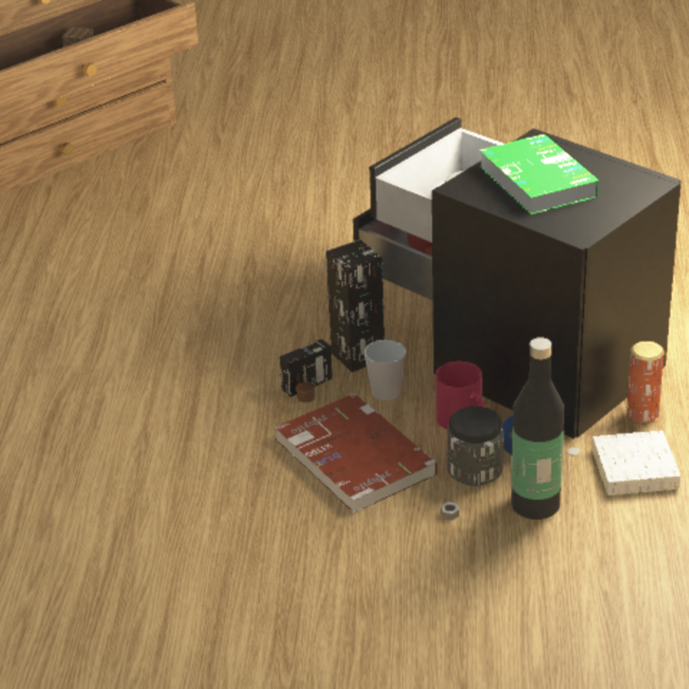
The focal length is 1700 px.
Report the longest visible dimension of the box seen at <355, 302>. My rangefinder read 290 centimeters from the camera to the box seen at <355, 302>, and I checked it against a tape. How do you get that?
Depth = 290.0 cm (your figure)
Edges: (353, 242), (359, 368)
Apparent size = √((359 − 353)² + (368 − 242)²) = 126 px
Physical size = depth × apparent size ÷ focal length = 290.0 × 126 ÷ 1700 = 21.5 cm
